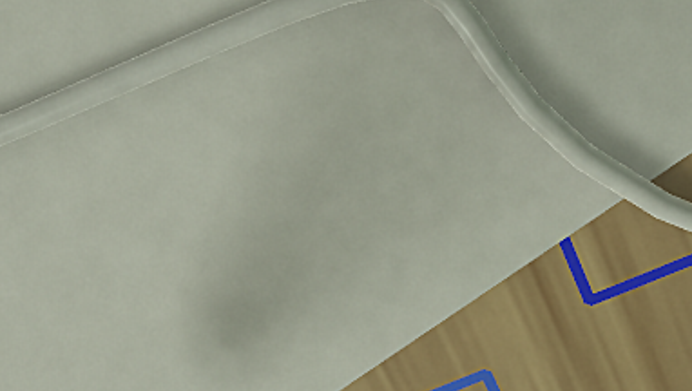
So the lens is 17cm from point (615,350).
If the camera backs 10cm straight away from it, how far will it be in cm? That would be 27cm.
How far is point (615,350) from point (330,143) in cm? I get 7cm.
